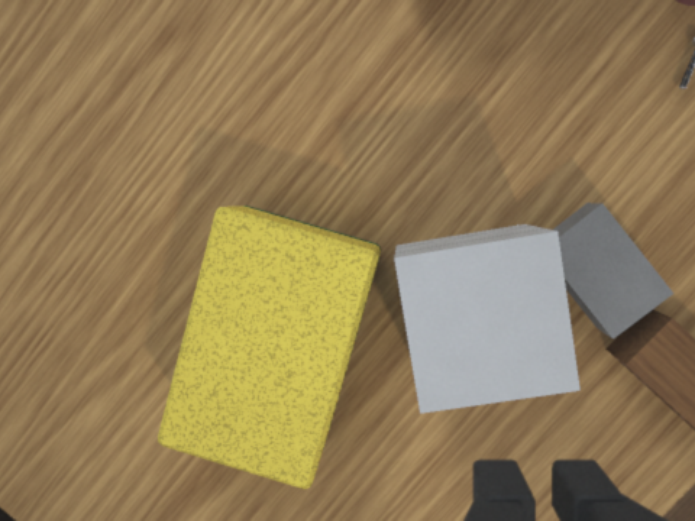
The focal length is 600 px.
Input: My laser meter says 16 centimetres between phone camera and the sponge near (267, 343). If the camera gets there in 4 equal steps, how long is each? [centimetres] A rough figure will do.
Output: 4 centimetres
